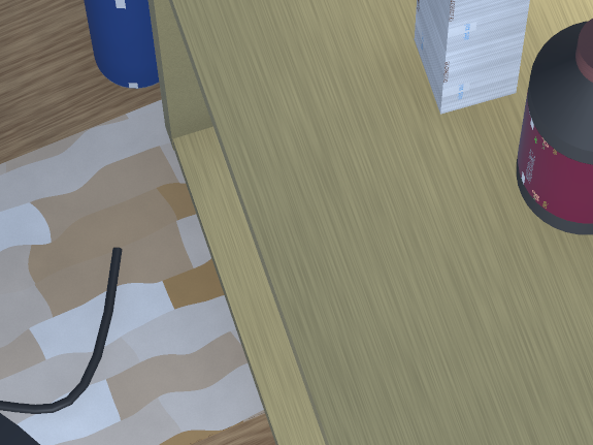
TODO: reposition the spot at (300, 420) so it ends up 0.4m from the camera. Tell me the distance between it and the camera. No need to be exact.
Around 1.6m.
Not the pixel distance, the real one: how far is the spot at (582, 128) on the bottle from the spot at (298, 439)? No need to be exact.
Close to 0.4m.
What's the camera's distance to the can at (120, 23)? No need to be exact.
Roughly 1.6m.
